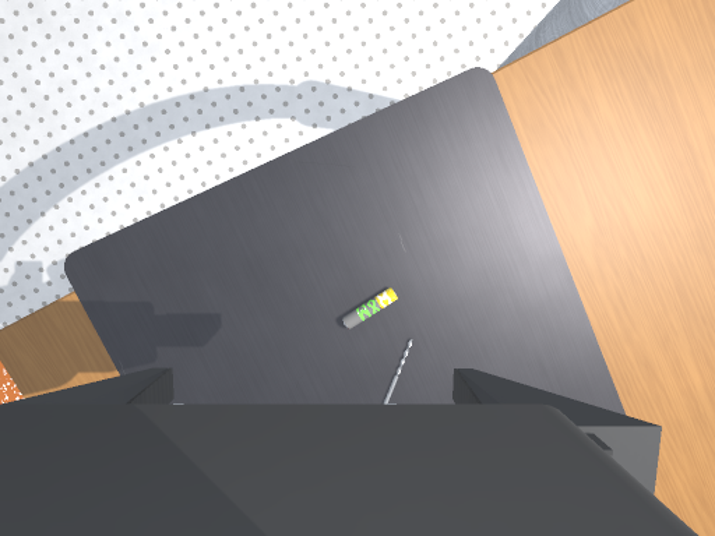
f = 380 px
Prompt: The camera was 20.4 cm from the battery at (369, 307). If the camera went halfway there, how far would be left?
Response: 10.2 cm

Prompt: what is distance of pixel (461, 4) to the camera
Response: 80.8 cm

